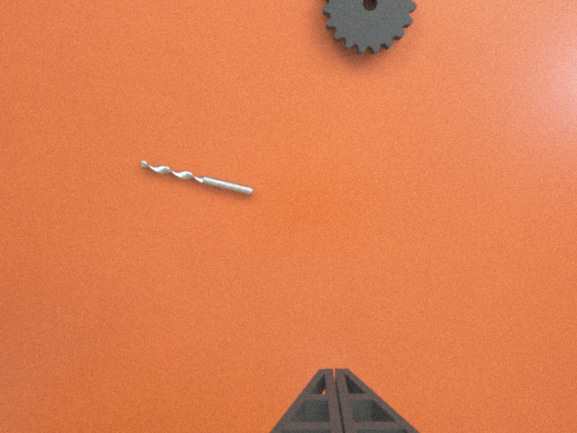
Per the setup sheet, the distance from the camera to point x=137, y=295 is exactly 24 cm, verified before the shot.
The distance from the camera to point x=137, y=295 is 24 cm.
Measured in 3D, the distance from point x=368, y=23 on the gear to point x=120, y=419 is 25 cm.
